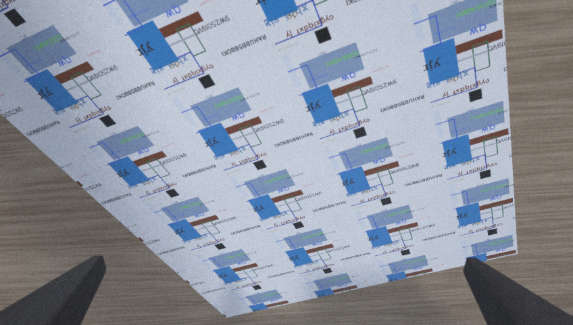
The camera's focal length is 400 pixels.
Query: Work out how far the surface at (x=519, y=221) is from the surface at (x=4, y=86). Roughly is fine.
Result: around 27 centimetres
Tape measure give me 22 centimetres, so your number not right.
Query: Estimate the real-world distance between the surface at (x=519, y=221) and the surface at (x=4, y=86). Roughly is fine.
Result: 22 centimetres
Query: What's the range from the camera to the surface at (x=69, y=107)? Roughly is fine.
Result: around 14 centimetres
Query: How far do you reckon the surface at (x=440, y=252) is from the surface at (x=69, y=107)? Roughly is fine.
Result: around 18 centimetres
